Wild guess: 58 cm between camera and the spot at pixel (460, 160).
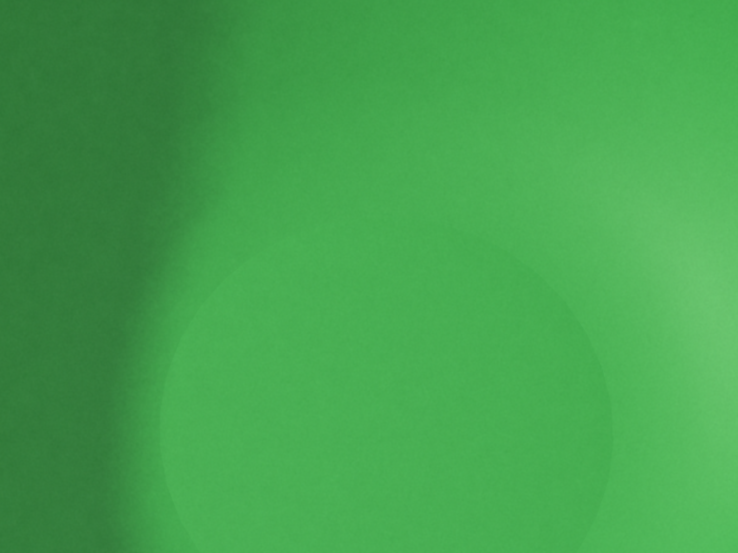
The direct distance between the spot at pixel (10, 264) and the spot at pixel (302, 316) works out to 5 cm.
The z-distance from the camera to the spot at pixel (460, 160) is 46 cm.
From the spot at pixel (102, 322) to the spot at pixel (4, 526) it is 4 cm.
